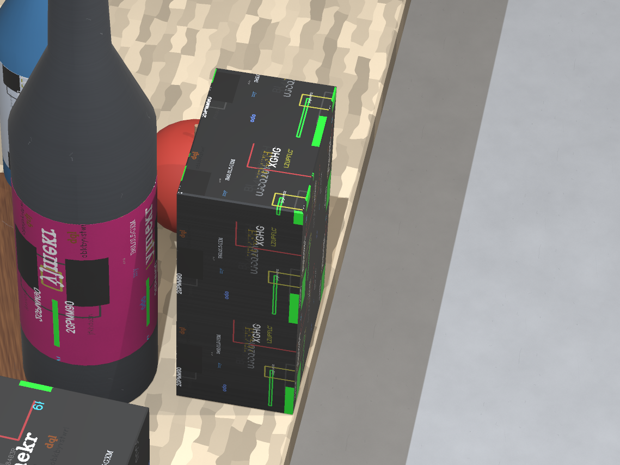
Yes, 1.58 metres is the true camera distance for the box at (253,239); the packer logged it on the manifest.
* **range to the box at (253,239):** 1.58 metres
